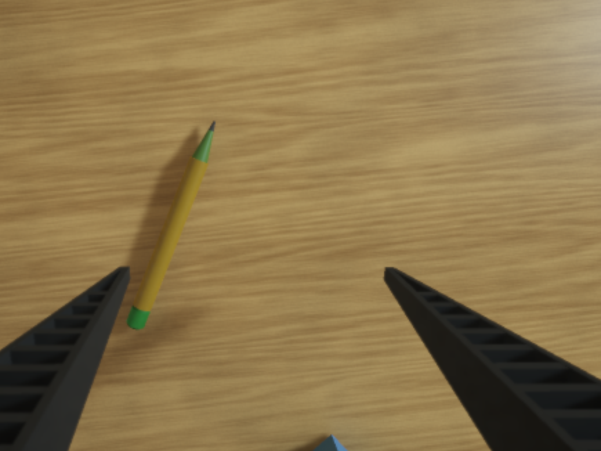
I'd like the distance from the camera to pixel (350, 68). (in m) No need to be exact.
About 0.17 m.
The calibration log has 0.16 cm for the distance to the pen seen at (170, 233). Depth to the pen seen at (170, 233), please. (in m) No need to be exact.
About 0.16 m, going by the photo. Is 0.16 cm a typo?
